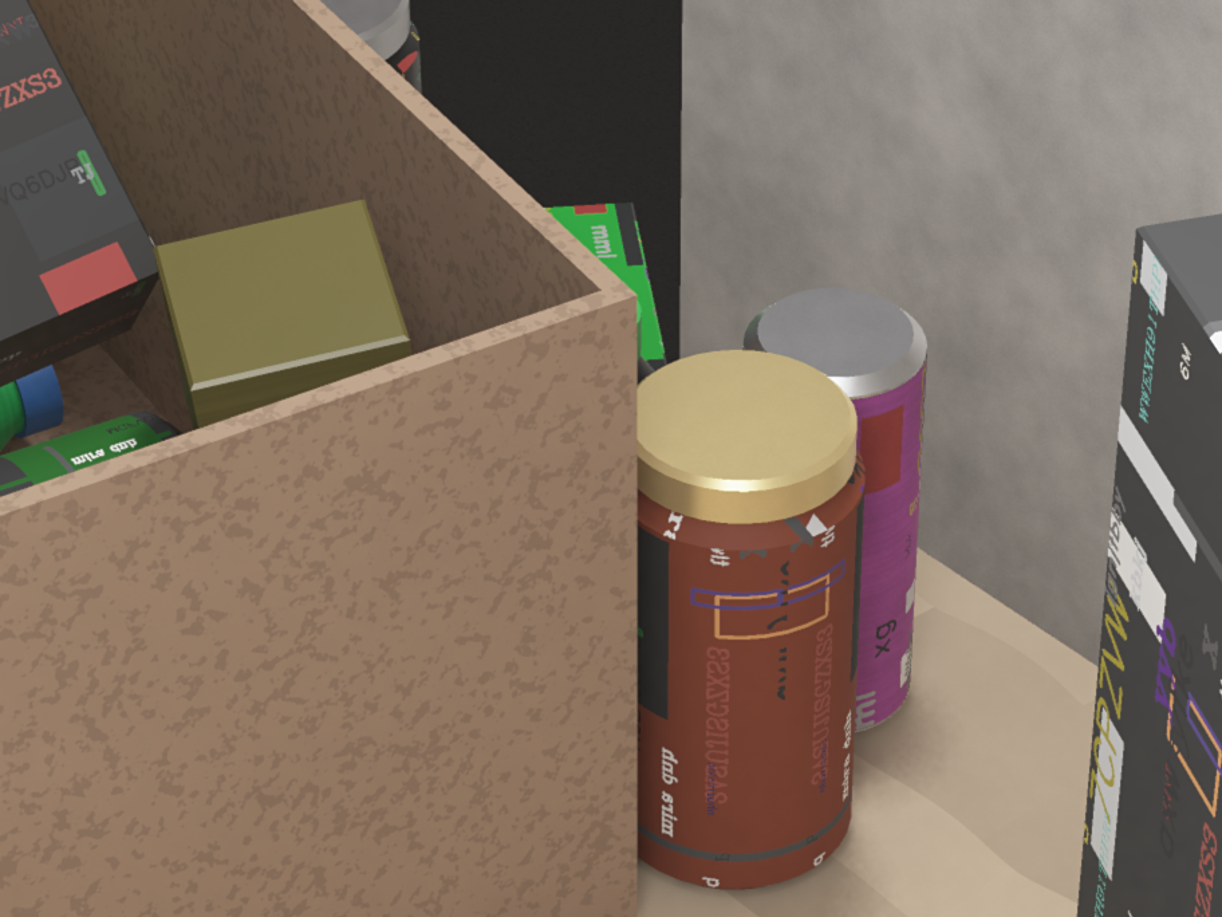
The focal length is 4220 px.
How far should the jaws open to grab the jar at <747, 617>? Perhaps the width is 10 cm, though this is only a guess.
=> I'd put it at 6.3 cm.
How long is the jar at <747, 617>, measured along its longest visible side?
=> 15.8 cm or so.
